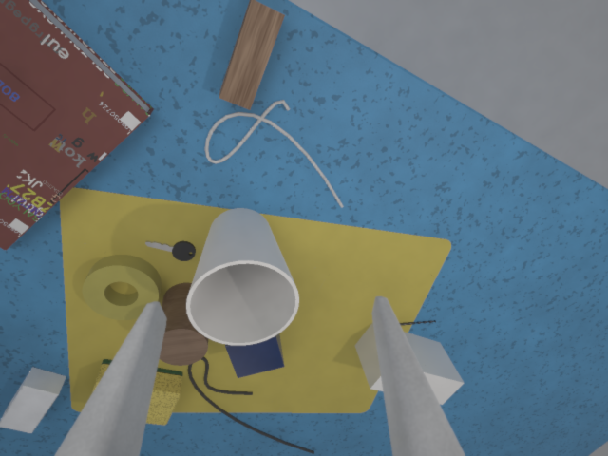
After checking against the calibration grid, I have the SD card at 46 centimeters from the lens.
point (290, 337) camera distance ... 49.7 centimeters
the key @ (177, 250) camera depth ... 40 centimeters
